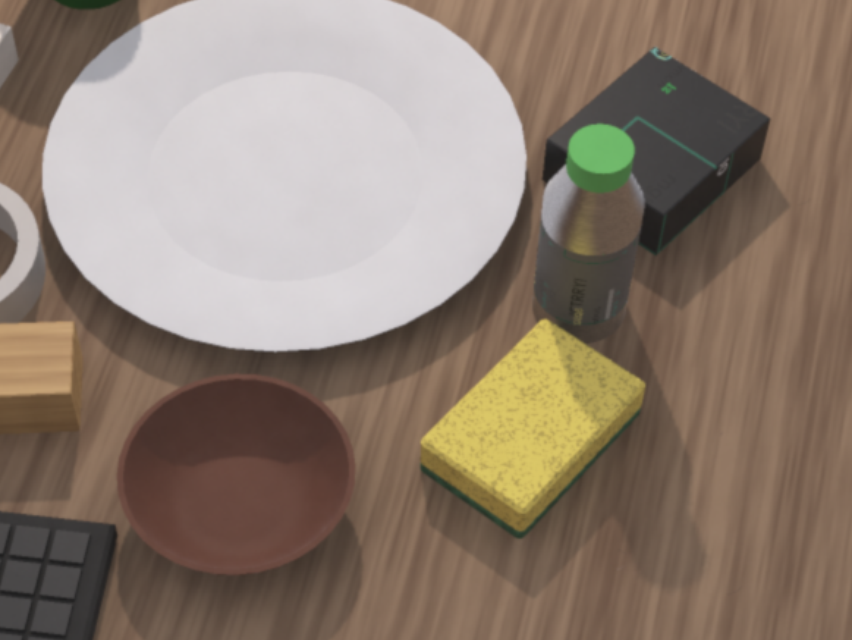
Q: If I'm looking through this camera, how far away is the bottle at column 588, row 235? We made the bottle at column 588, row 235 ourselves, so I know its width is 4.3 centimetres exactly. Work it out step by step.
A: Actual span = 4.3 cm, as given
Edge pixels: (540, 224), (637, 240)
Span in pixels = √((637 − 540)² + (240 − 224)²) = 98 px
Focal length ≈ 1900 px
Depth = focal length × actual span ÷ span in pixels = 1900 × 4.3 ÷ 98 = 83.4 cm
